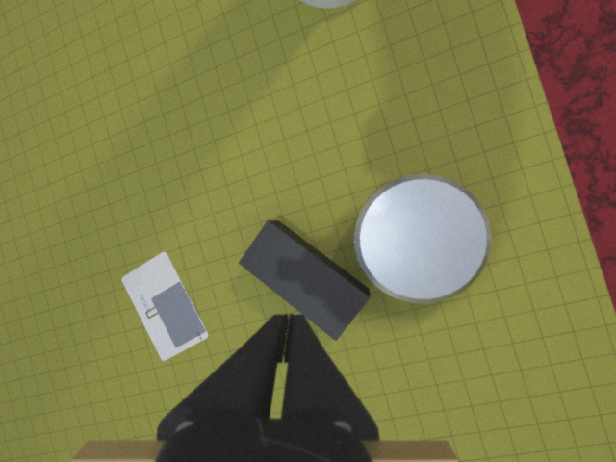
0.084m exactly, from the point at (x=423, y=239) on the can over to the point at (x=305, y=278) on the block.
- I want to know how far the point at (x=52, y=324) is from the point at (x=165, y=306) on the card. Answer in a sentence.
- A string stretched from the point at (x=165, y=306) on the card to the point at (x=52, y=324) would measure 0.129m.
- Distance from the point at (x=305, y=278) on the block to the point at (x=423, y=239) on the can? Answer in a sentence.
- The vector from the point at (x=423, y=239) on the can to the point at (x=305, y=278) on the block has a length of 0.084m.
